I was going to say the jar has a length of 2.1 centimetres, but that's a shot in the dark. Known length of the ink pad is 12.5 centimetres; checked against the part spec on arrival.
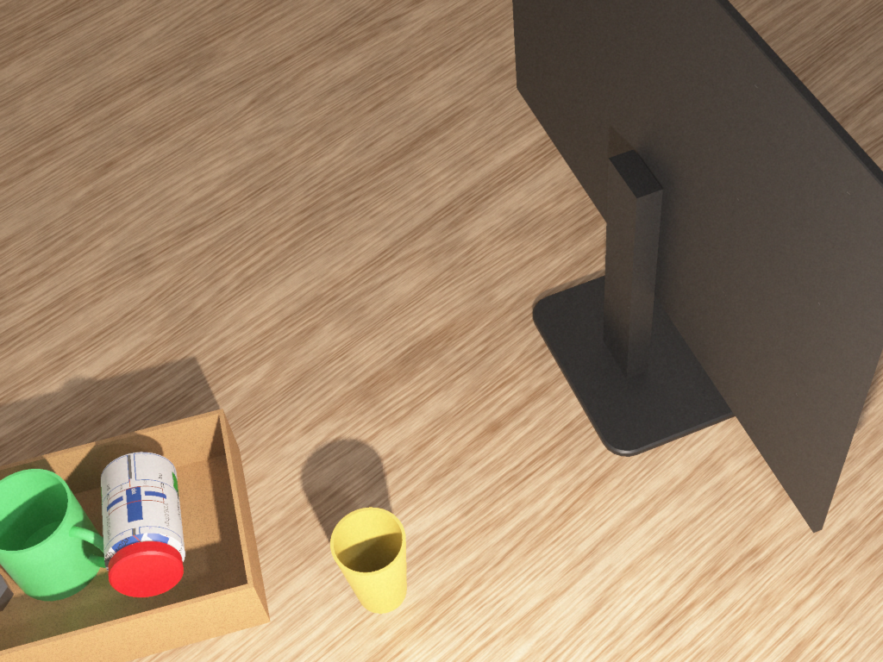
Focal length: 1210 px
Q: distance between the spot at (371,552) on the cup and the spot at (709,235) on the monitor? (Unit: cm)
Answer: The segment joining the spot at (371,552) on the cup and the spot at (709,235) on the monitor has a length of 42.7 centimetres.
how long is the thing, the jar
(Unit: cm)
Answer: The longest visible dimension of the jar is 13.4 centimetres.
